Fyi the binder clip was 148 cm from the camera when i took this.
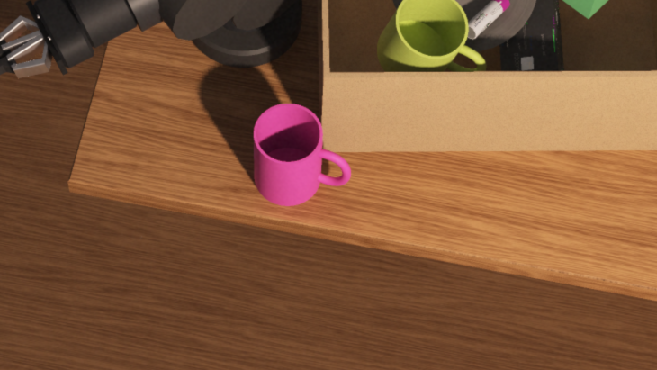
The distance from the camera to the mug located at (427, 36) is 243 cm.
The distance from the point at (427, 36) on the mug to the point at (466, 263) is 26 cm.
